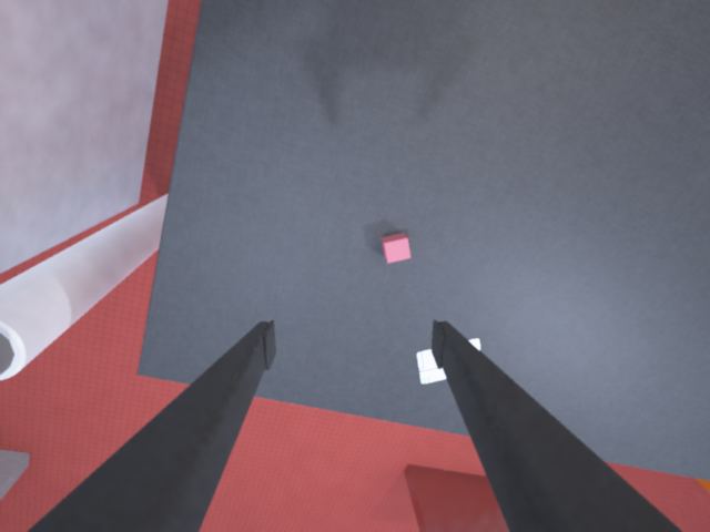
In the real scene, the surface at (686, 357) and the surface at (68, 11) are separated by 106 cm, point to point.
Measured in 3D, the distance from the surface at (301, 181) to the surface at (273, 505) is 159 cm.
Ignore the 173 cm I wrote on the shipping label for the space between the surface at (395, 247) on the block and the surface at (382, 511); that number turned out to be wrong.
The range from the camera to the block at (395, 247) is 41 cm.
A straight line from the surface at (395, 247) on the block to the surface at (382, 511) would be 163 cm long.
